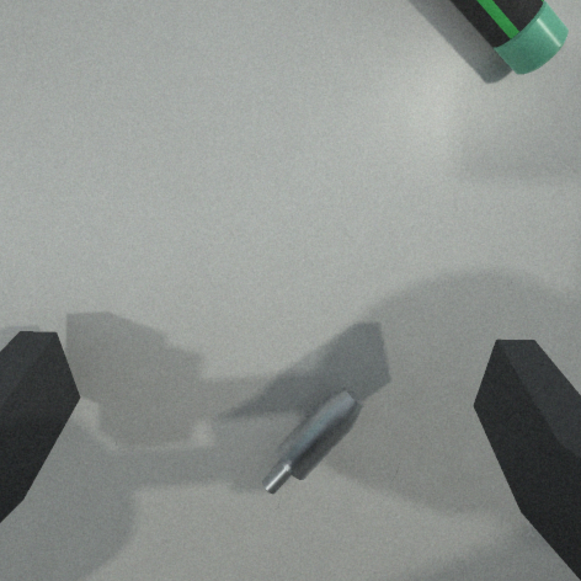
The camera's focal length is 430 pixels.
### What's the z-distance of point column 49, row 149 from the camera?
0.102m, roughly.

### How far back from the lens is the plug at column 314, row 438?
I'd estimate 0.127m.

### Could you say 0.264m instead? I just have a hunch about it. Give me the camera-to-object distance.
Roughly 0.127m.

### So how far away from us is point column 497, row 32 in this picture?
0.106m, roughly.

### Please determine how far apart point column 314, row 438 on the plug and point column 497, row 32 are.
Just about 0.119m.

